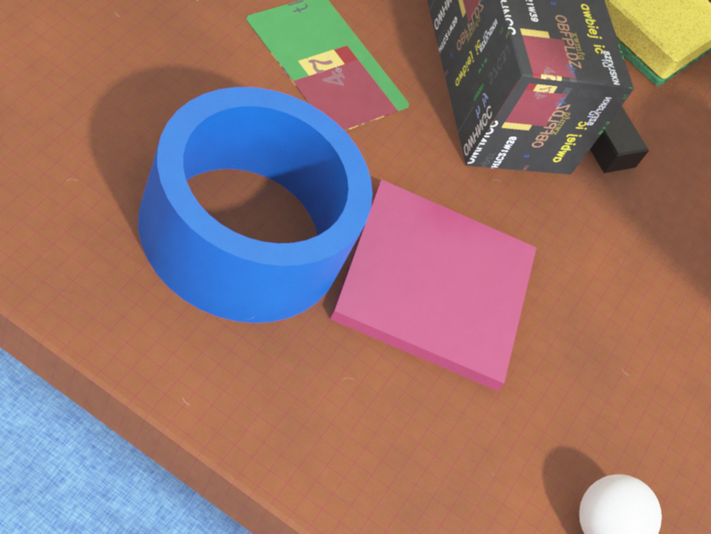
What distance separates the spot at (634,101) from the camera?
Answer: About 0.743 m.
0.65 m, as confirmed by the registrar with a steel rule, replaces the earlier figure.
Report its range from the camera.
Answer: 0.65 m.
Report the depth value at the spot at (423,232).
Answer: About 0.549 m.
